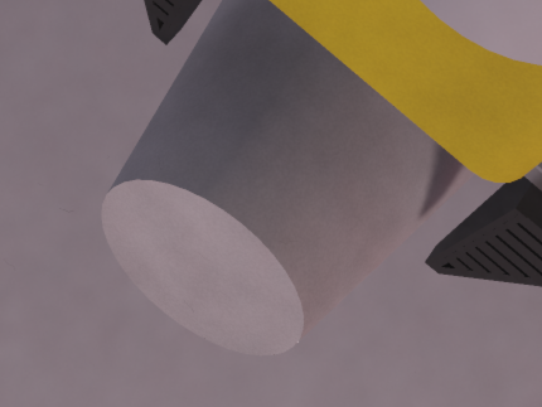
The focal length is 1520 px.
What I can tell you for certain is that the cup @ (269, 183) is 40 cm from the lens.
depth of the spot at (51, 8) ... 132 cm.
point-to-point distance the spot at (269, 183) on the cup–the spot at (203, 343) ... 90.8 cm.
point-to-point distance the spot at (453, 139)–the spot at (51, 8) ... 100 cm.
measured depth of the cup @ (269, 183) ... 40 cm.
